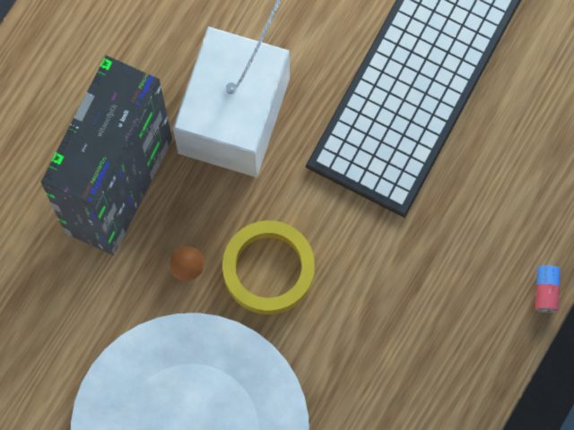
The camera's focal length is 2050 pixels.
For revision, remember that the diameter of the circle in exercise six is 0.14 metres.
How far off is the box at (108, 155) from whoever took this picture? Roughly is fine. 2.1 metres
